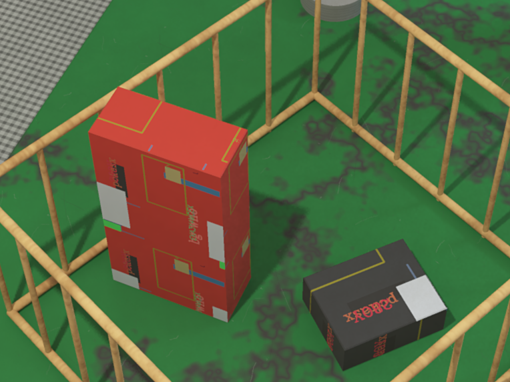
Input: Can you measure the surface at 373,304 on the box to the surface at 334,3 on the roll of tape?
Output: 299mm
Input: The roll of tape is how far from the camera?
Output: 1113mm
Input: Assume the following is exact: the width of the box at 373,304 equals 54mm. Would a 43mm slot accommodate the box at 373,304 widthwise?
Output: no
